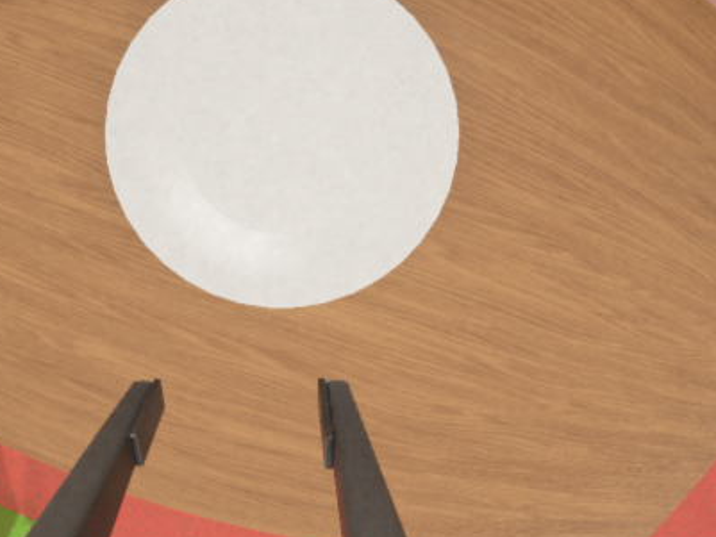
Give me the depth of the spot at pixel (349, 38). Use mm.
about 335 millimeters
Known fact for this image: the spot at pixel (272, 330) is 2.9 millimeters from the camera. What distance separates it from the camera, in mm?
Roughly 431 millimeters. The 2.9 millimeters figure must have the wrong number or unit.
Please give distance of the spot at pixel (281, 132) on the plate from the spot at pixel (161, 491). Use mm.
about 412 millimeters
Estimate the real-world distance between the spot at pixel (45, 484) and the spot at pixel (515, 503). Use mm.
about 1470 millimeters
